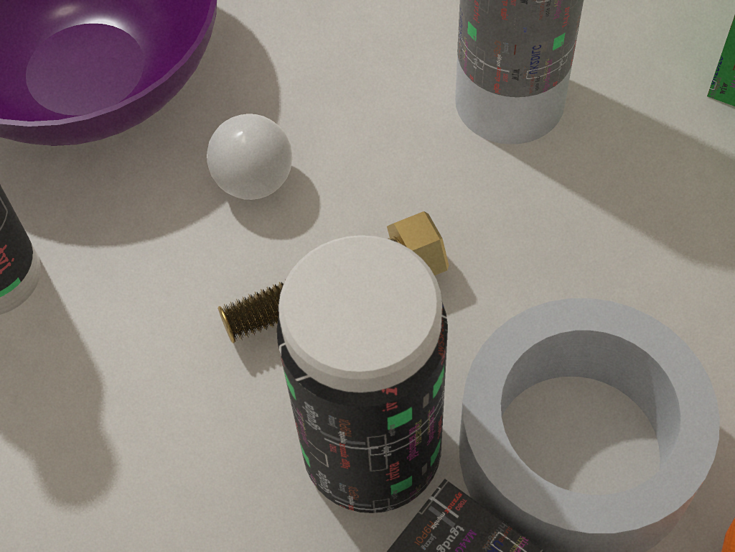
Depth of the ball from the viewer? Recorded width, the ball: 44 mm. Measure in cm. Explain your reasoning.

True size ≈ 4.4 cm, as given
Edge pixels: (211, 137), (287, 175)
Size in the image = √((287 - 211)² + (175 - 137)²) = 85 px
Focal length ≈ 1170 px
Distance from the camera = focal length × true size / size in the image = 1170 × 4.4 / 85 = 60.6 cm
